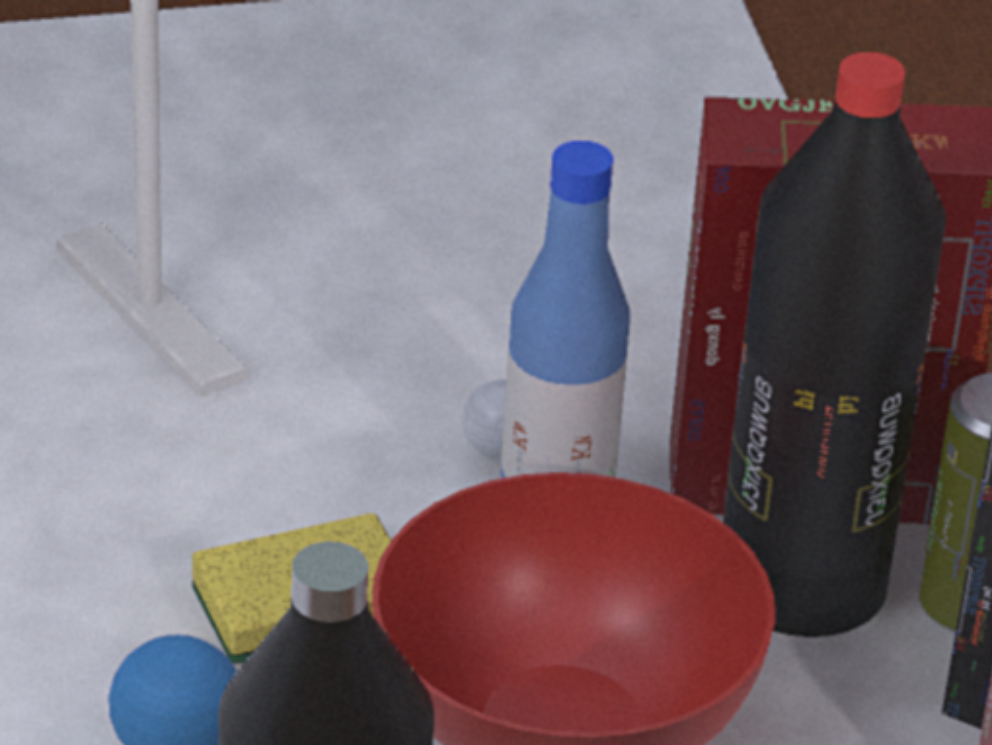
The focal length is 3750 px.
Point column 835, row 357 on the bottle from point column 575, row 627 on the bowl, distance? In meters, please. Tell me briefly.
Estimated: 0.2 metres.
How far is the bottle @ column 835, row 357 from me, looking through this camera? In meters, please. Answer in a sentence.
It's 1.79 metres away.
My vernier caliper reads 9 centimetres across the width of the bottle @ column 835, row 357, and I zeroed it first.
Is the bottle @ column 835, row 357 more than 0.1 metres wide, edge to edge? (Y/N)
N.
